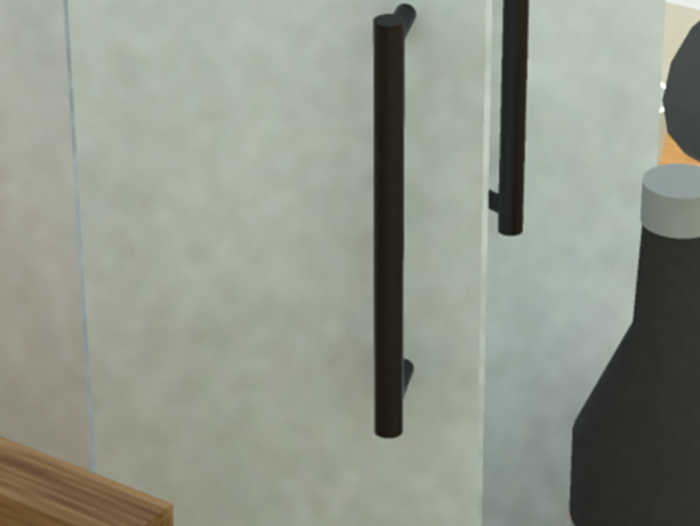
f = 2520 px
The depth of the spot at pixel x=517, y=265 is 114.8 centimeters.
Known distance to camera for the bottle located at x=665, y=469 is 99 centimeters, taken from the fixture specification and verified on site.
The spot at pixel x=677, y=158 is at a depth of 369.6 centimeters.
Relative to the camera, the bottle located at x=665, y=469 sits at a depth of 99 centimeters.
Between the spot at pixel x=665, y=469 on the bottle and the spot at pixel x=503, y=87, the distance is 17.7 centimeters.
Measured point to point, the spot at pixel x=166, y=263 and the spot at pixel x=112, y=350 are 4.8 centimeters apart.
